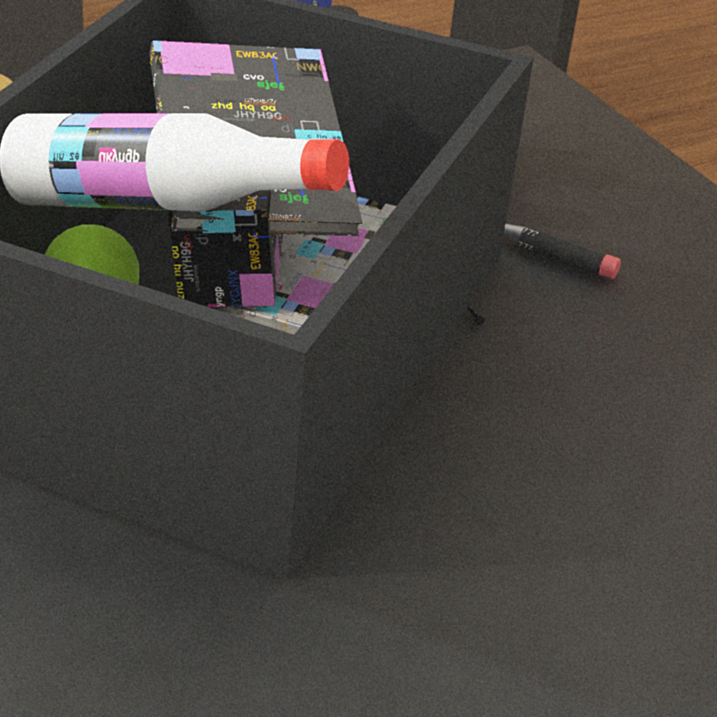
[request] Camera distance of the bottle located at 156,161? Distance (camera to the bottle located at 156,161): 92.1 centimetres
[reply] 92.1 centimetres
